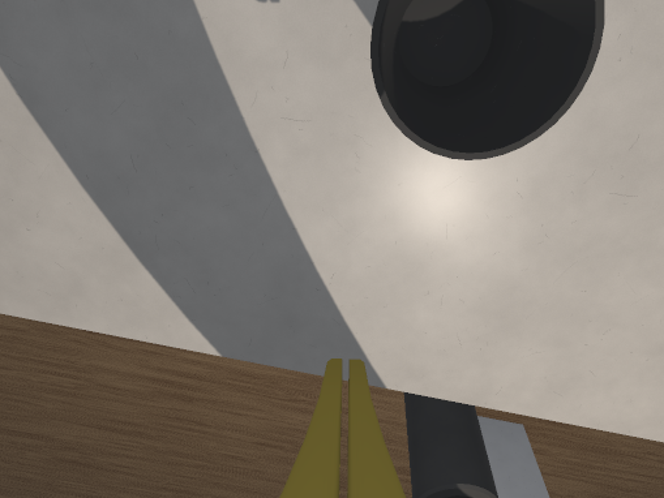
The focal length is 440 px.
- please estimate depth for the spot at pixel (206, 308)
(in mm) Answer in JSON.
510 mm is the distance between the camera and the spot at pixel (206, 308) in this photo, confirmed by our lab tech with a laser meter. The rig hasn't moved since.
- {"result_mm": 510}
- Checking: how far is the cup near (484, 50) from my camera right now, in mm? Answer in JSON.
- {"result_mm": 360}
